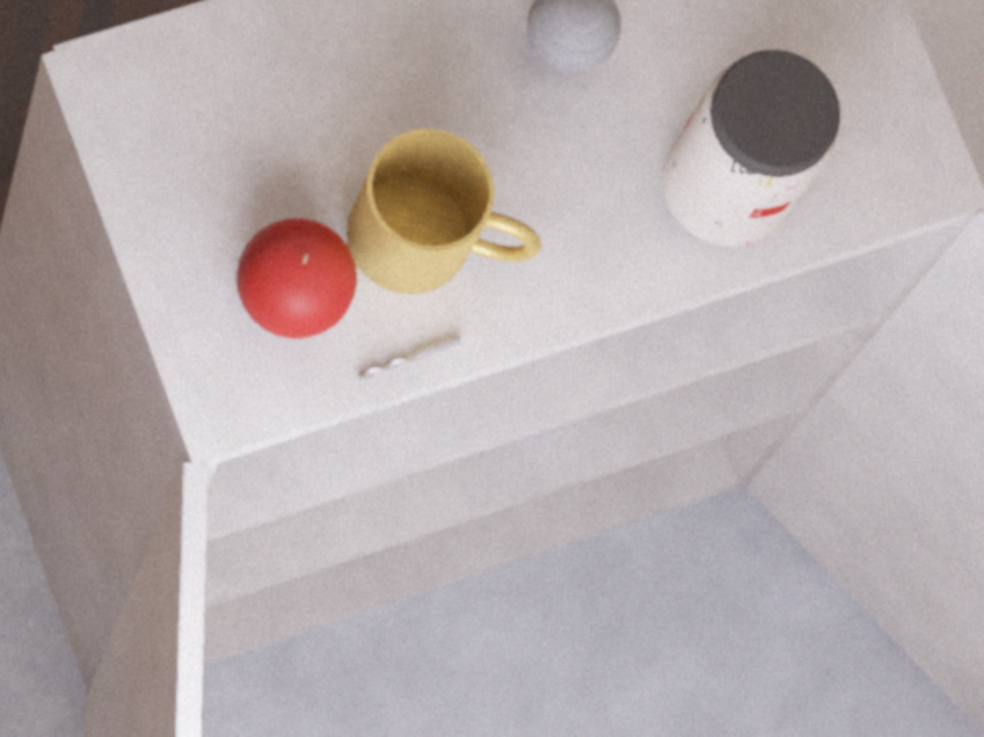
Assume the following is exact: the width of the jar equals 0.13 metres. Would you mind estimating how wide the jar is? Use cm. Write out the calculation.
True size = 13.0 cm (from the question)
There's nothing to calculate: the width is 13.0 cm.
